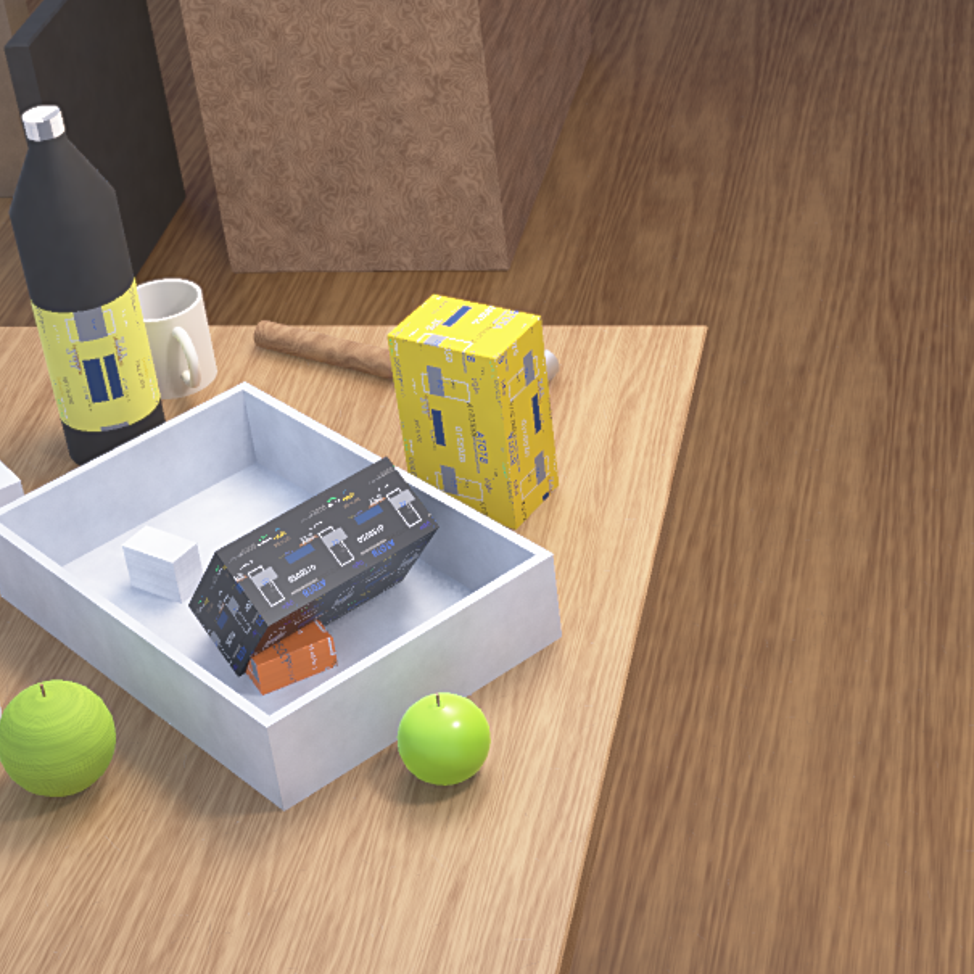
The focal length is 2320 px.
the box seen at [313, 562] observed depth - 1.67m
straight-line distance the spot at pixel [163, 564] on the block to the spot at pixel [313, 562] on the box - 0.17m
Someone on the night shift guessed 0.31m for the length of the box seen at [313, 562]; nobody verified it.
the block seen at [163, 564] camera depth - 1.79m
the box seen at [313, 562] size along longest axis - 0.18m
